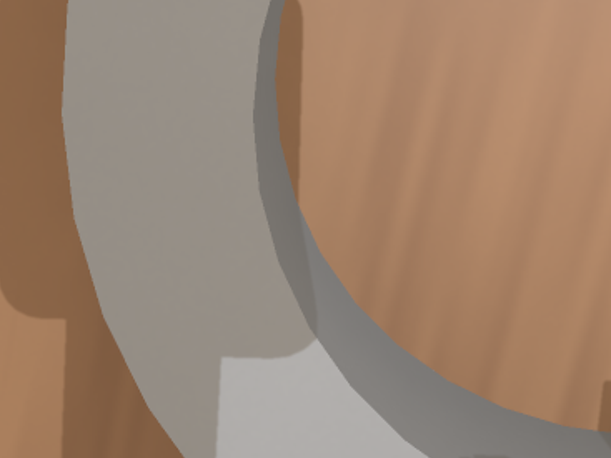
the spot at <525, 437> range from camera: 126 millimetres
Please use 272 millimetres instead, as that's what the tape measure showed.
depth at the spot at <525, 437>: 272 millimetres
